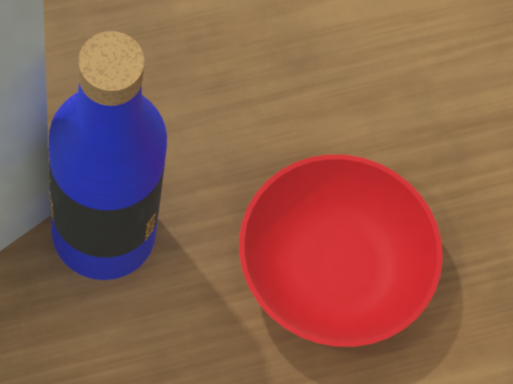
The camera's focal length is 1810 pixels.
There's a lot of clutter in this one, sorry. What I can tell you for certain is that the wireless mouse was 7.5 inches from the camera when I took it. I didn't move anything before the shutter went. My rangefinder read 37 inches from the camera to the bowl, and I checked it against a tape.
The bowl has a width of 4 inches.
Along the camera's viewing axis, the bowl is 37 inches out.
